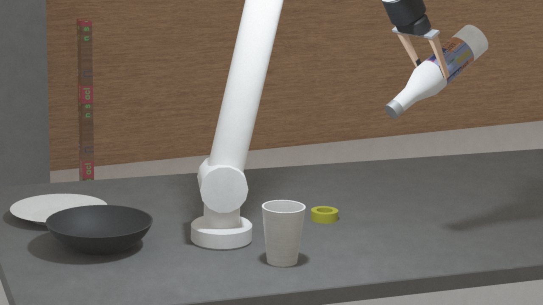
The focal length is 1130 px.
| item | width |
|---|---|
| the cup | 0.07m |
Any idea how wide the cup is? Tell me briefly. 0.07m wide.
